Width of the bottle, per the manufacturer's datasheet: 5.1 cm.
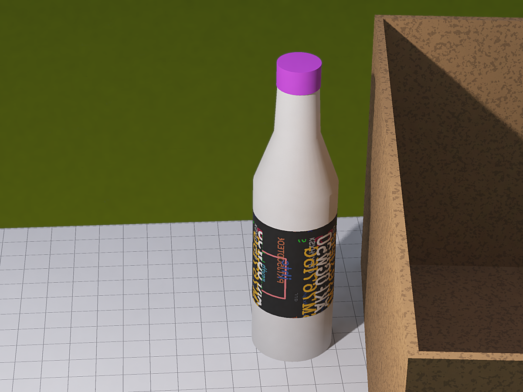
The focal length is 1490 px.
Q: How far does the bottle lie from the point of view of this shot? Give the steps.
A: Real size = 5.1 cm (from the question)
Opposite edges: (252, 206), (337, 207)
Apparent size = √((337 - 252)² + (207 - 206)²) = 85 px
Depth = focal length × real size / apparent size = 1490 × 5.1 / 85 = 89.4 cm
